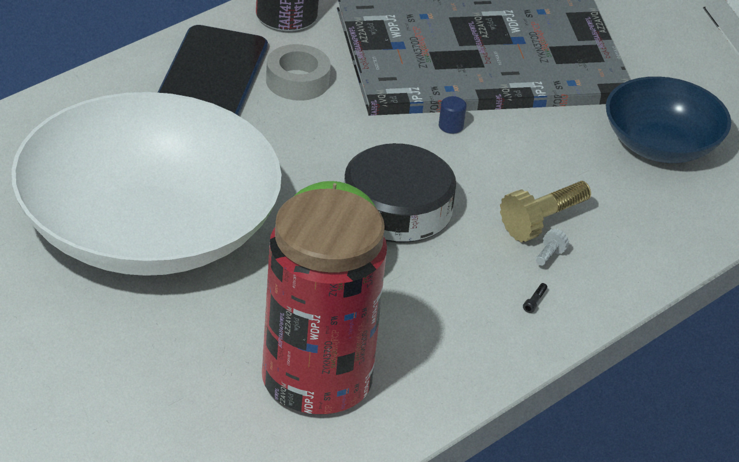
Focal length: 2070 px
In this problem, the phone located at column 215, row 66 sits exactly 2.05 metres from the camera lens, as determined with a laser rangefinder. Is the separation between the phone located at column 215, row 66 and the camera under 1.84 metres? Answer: nope
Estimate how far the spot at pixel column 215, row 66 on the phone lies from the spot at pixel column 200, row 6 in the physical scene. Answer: 1.79 metres
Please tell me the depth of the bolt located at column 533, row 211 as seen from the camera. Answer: 1.87 metres
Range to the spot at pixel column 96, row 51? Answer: 3.68 metres
